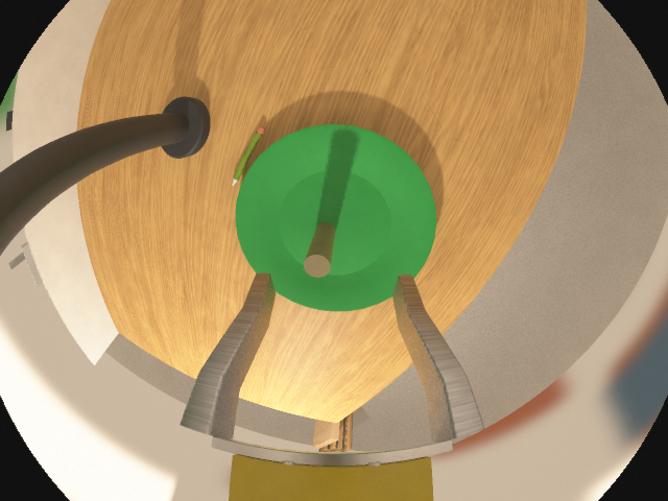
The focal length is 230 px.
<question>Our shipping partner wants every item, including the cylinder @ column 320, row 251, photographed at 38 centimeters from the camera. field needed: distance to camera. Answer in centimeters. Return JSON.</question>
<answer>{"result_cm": 23}</answer>
